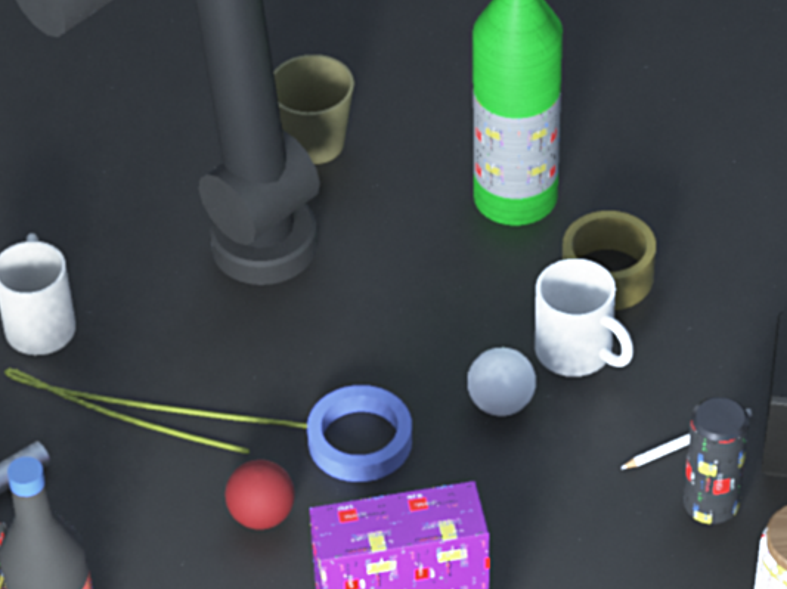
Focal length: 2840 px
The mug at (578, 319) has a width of 8 cm.
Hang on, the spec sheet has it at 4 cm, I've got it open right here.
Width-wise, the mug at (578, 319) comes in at 4 cm.
